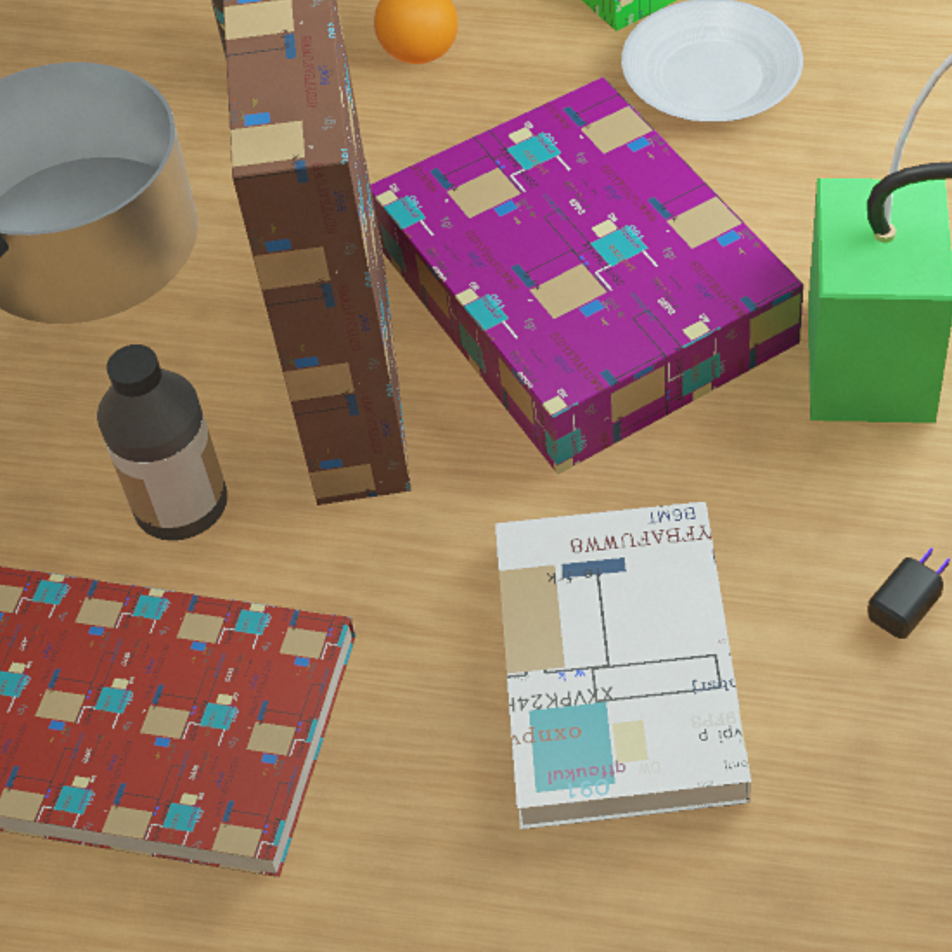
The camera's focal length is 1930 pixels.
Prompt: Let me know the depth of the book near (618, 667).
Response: Approximately 45.1 in.

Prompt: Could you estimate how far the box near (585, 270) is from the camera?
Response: Approximately 51.2 in.

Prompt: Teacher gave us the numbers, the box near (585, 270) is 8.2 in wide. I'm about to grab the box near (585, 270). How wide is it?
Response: 8.2 in.

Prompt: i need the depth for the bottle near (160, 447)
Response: Approximately 46.1 in.

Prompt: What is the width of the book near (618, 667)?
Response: Approximately 5.2 in.

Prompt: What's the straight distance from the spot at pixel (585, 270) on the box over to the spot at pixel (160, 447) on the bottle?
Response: Approximately 12.1 in.

